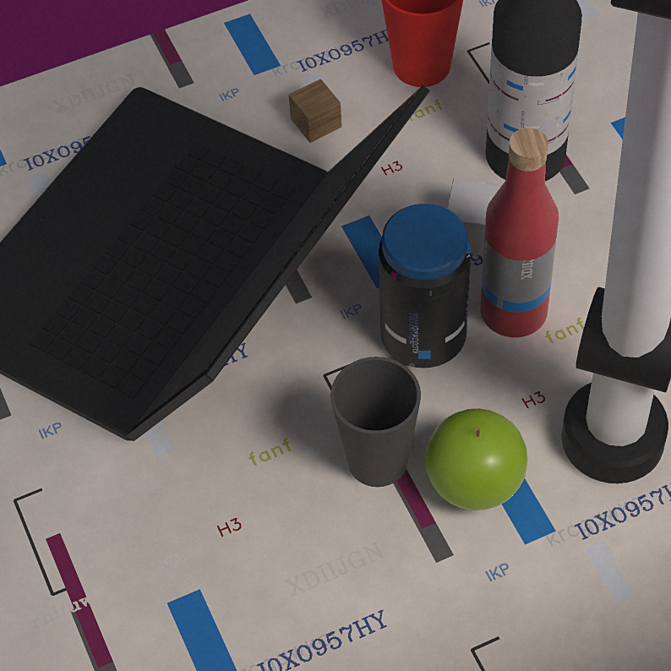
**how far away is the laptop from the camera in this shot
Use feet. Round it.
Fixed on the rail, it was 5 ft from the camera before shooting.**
5 ft.

